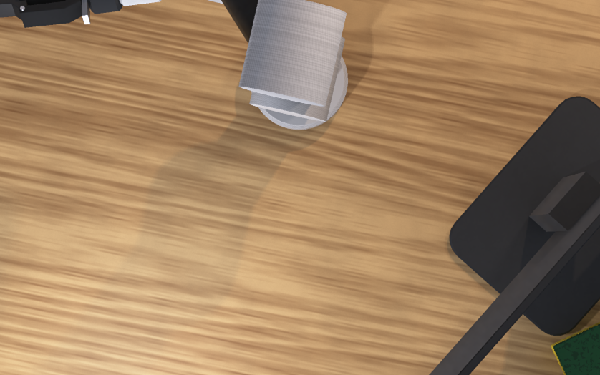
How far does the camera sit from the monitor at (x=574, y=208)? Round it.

2.7 meters

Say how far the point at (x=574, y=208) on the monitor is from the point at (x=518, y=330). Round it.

0.3 meters

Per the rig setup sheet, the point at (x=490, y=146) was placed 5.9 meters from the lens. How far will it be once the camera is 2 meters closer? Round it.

3.9 meters

